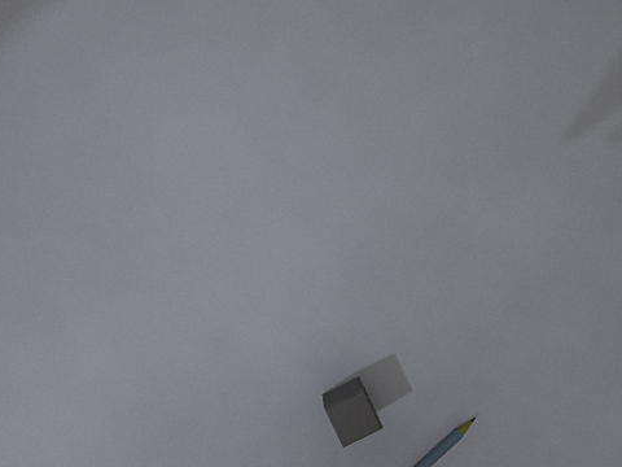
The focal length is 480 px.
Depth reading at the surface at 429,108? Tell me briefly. I'd estimate 0.32m.
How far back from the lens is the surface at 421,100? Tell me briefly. The surface at 421,100 sits about 0.32m away.
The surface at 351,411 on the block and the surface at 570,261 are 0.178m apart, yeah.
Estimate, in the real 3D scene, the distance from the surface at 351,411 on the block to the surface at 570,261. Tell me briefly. That's given as 0.178m.
